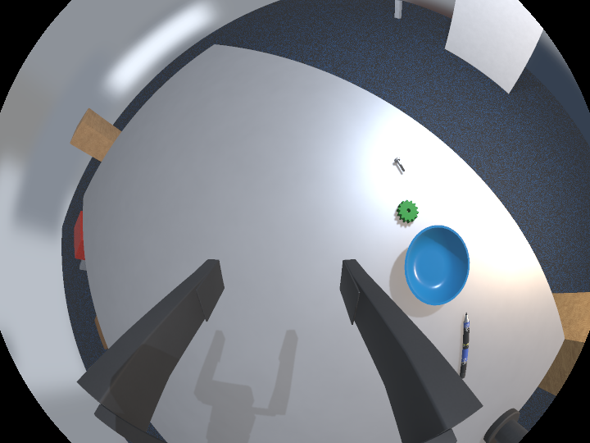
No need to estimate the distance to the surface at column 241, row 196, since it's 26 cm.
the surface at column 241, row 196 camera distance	26 cm.
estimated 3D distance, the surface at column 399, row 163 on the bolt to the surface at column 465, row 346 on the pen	24.9 cm.
